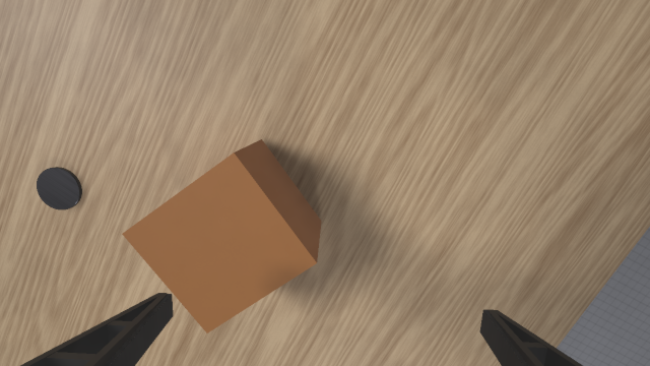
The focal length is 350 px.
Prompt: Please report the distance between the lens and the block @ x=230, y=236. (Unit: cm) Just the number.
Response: 12.3

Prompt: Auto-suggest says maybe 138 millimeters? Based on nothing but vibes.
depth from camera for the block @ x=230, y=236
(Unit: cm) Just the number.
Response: 12.3

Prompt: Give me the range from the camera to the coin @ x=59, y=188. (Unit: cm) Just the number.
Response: 16.8

